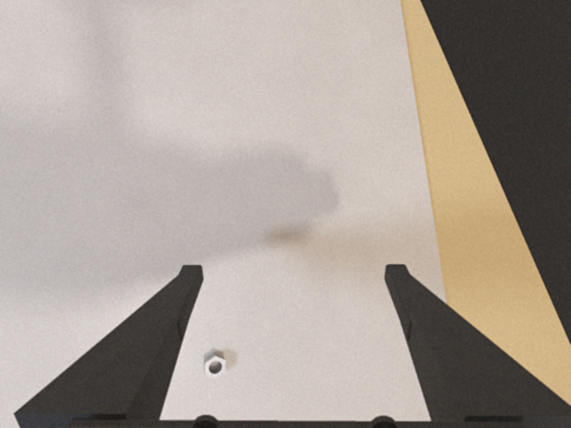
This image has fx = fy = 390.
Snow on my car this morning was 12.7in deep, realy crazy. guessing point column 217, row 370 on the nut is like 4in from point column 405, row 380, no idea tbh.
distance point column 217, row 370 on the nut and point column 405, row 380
Just about 4.4in.
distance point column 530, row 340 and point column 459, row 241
Roughly 3.7in in a straight line.
